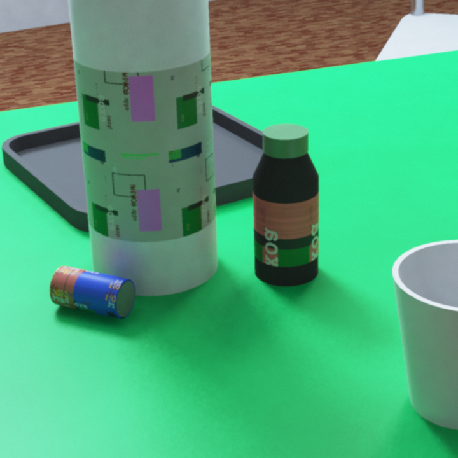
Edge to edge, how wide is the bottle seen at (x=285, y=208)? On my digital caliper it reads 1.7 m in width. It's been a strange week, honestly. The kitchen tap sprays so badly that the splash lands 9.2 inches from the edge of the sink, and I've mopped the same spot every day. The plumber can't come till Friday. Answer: Roughly 1.7 inches. The 1.7 m figure must have the wrong number or unit.
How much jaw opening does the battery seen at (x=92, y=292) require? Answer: About 1 inch
